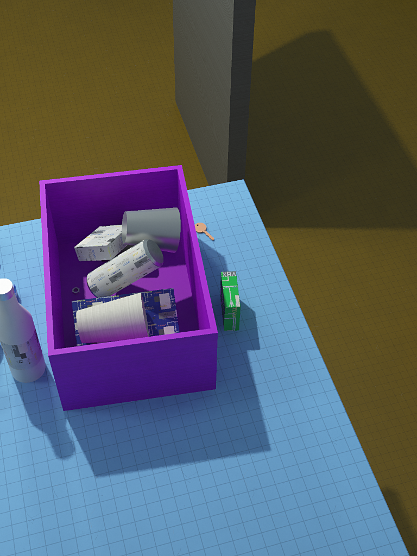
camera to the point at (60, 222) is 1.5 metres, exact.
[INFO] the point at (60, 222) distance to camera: 1.5 metres.
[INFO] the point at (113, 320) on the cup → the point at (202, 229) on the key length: 0.4 metres.
